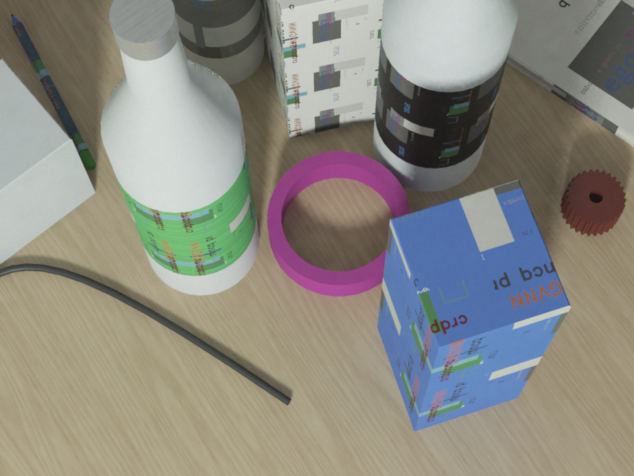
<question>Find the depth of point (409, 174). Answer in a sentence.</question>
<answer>I'd estimate 866 mm.</answer>
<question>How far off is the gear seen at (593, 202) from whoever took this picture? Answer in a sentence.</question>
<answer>I'd estimate 858 mm.</answer>
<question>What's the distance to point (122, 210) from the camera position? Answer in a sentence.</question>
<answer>It's 883 mm away.</answer>
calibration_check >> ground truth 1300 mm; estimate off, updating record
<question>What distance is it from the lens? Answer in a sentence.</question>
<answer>That's 1300 mm.</answer>
